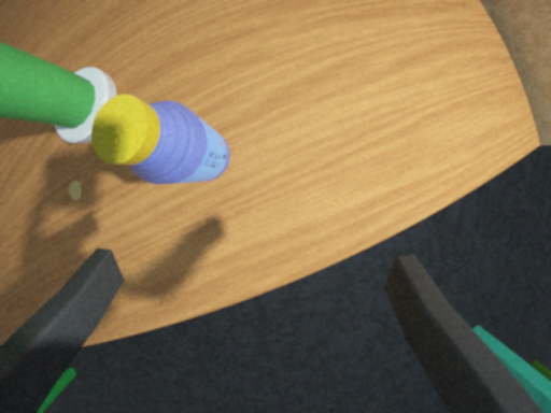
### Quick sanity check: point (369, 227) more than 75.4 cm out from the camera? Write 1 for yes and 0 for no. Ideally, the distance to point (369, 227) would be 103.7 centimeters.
0

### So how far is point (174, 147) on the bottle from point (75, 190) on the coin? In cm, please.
about 22.1 cm

